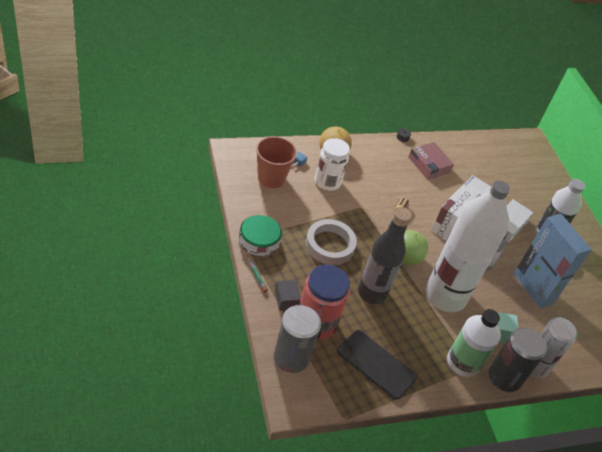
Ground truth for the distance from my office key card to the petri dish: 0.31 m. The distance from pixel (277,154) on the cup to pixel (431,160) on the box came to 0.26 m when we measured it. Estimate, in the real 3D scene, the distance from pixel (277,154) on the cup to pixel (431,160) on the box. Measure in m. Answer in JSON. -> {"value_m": 0.26}
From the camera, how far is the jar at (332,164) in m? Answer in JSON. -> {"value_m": 1.16}
